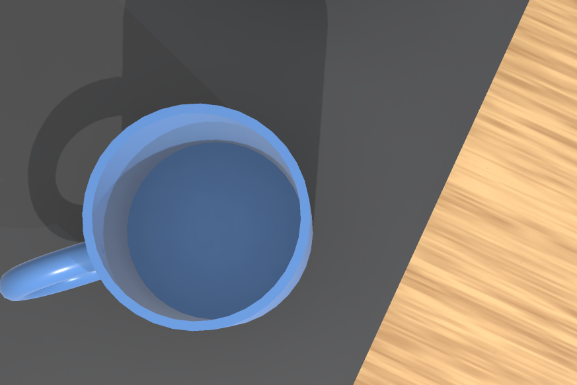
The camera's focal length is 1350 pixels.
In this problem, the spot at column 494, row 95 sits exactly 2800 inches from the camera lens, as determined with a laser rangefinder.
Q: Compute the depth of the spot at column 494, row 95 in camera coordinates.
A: I think there's been a mix-up: it looks like 37 inches, not 2800 inches.
